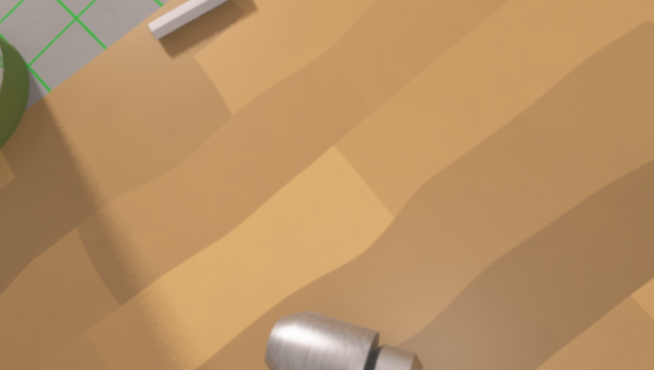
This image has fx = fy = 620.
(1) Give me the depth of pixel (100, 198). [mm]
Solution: 217 mm
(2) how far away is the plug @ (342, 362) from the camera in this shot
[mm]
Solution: 164 mm
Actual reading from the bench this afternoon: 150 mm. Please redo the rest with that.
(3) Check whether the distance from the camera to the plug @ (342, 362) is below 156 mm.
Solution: yes
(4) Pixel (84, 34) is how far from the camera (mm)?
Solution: 218 mm
